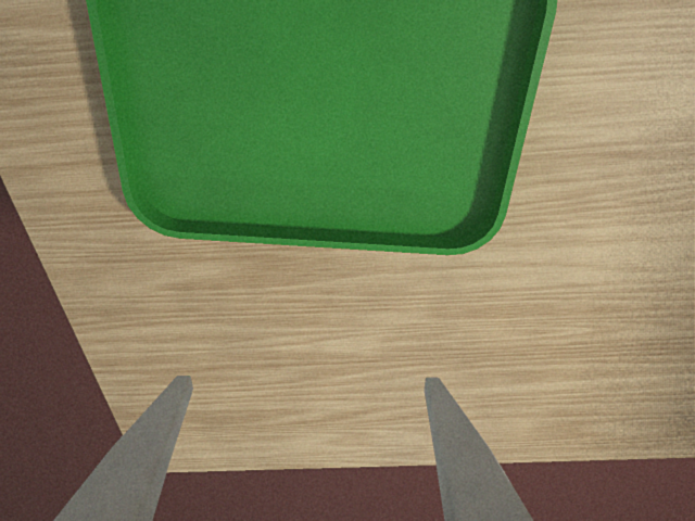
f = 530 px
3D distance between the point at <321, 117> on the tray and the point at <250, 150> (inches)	2.1
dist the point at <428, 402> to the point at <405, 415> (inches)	13.8
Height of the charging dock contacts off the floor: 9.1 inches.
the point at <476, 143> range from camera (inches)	13.5
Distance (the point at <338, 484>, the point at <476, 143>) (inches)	58.3
